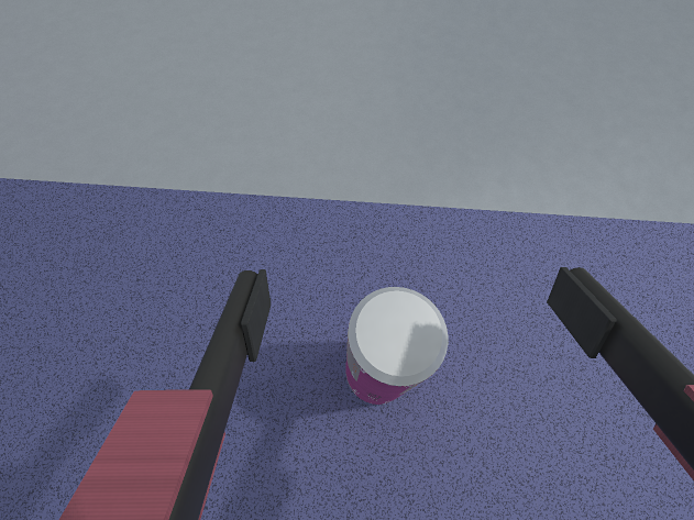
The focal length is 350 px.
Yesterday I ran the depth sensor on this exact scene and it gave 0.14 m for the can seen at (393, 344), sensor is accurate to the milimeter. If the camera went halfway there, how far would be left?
0.07 m
